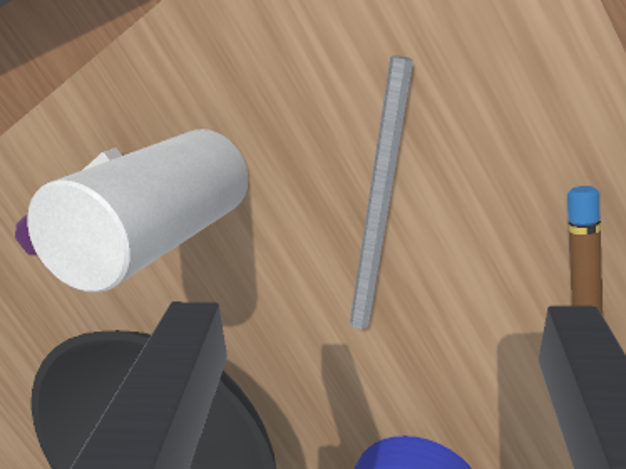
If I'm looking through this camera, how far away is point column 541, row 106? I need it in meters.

Approx. 0.146 m

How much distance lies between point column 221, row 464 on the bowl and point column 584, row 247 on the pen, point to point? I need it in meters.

Approx. 0.158 m

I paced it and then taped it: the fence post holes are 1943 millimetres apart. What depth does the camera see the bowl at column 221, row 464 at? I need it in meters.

Approx. 0.23 m

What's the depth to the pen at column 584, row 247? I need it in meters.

Approx. 0.146 m

